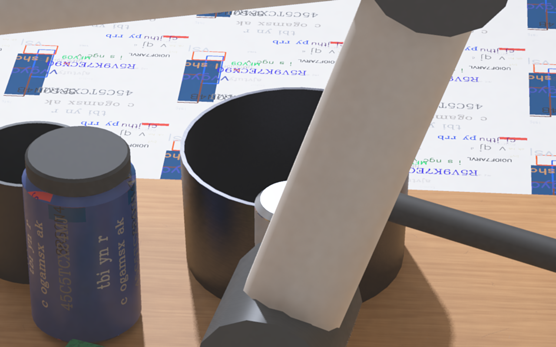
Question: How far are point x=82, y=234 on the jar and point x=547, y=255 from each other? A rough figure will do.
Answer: 0.3 m

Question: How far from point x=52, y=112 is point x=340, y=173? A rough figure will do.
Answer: 1.9 m

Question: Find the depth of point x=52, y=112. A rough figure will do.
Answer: 3.1 m

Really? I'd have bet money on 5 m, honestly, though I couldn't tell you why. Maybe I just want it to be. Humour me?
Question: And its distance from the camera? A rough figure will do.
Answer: 3.1 m

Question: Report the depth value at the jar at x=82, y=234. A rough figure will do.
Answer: 1.6 m

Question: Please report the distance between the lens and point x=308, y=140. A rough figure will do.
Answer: 1.3 m

